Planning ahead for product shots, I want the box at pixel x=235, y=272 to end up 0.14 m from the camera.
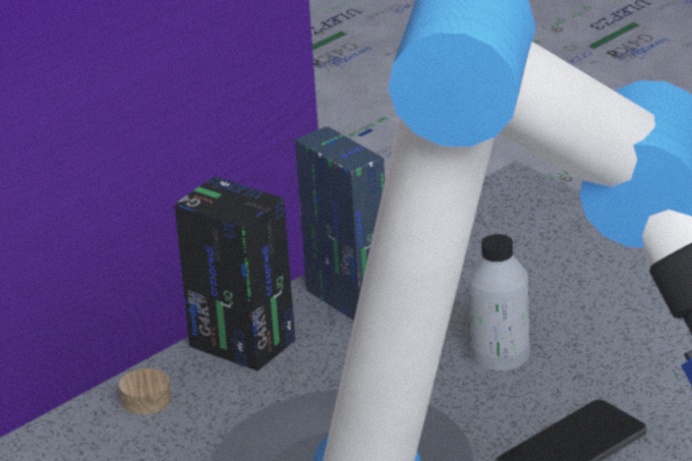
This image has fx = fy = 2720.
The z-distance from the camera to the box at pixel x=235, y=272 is 2.6 m.
